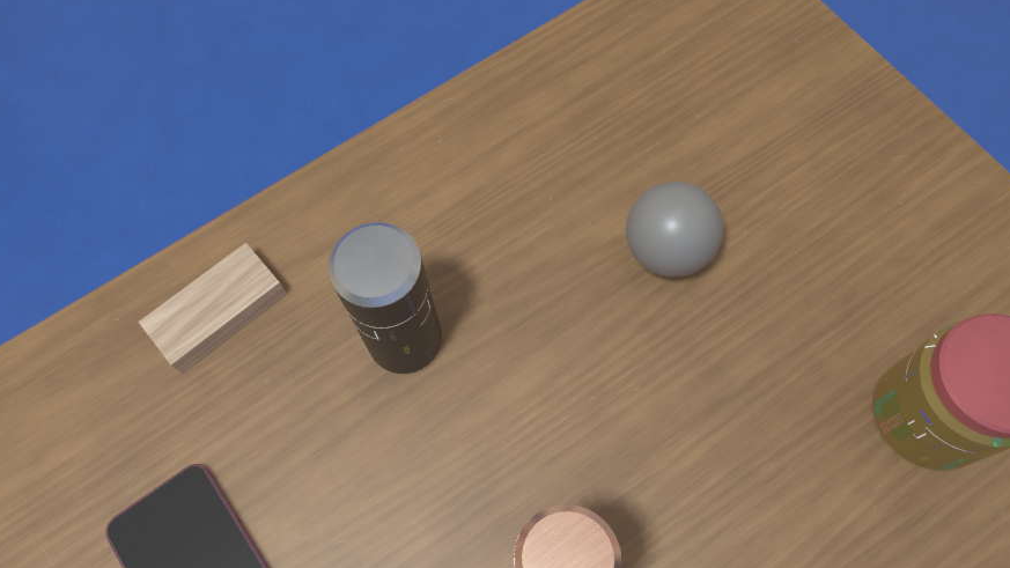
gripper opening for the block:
0.047 meters
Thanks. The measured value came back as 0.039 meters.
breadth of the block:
0.039 meters
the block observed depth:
0.48 meters
